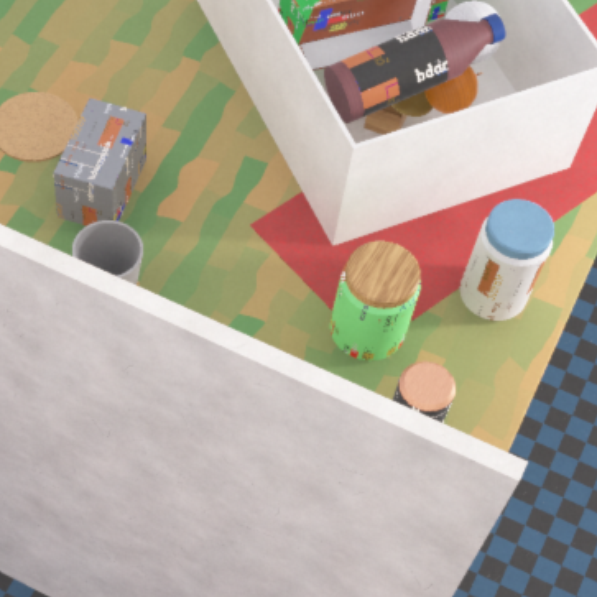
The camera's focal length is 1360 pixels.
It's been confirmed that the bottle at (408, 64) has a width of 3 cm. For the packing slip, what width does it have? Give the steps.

Physical span = 3.0 cm (your figure)
So the width is 3.0 cm.
